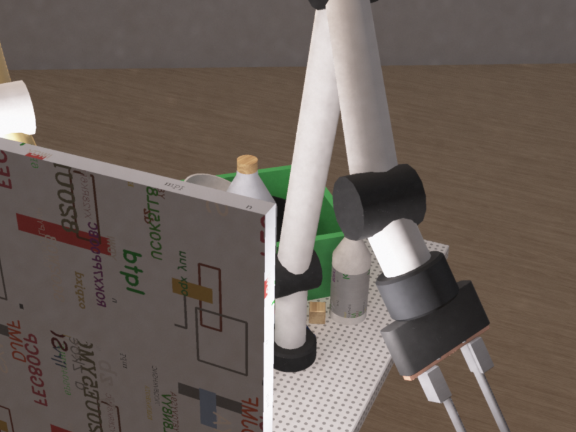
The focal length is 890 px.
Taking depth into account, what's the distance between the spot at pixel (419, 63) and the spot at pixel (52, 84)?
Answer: About 1881 mm.
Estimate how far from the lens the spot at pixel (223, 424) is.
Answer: About 853 mm.
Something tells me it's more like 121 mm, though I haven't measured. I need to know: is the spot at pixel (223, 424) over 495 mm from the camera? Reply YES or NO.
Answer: YES.
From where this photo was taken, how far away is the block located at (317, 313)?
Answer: About 1442 mm.
